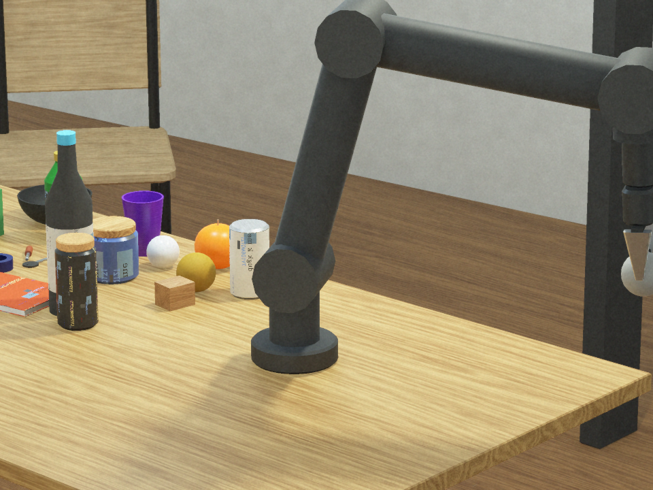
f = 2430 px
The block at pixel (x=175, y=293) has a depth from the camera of 3.98 m.
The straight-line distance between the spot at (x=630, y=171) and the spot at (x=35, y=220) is 1.32 m.
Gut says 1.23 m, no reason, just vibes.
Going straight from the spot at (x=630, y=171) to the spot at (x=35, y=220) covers 1.32 m.
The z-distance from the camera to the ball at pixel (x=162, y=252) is 4.16 m.
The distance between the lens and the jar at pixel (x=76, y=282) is 3.87 m.
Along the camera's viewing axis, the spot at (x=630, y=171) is 3.52 m out.
